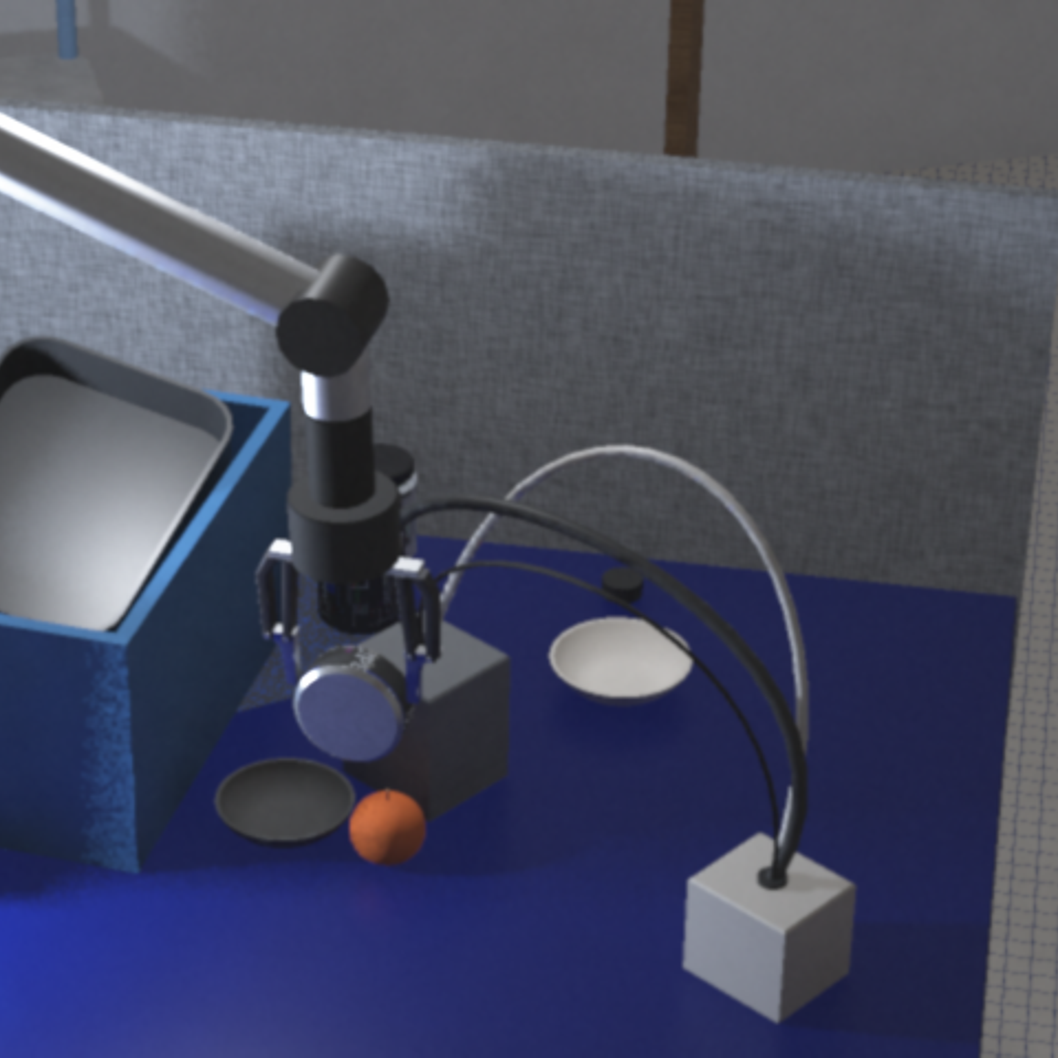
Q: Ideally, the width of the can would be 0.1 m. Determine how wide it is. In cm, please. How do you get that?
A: Depth ≈ 249.6 cm
Endpoints: (304, 675), (404, 731)
Size in the image = √((404 − 304)² + (731 − 675)²) = 115 px
Focal length ≈ 3400 px
Real size = depth × size in the image / focal length = 249.6 × 115 / 3400 = 8.4 cm
